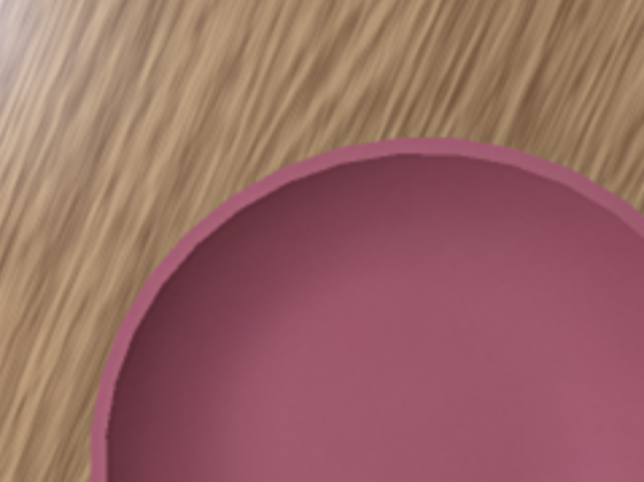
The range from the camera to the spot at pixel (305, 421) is 20cm.
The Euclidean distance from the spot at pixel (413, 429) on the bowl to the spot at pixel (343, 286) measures 3cm.
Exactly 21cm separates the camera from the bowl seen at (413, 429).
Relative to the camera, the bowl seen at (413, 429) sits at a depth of 21cm.
